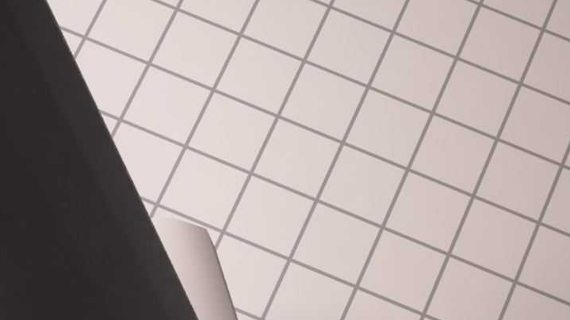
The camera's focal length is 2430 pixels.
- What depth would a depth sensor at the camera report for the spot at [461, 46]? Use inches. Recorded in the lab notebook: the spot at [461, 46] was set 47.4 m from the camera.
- Roughly 47.4in. The 47.4 m figure must have the wrong number or unit.
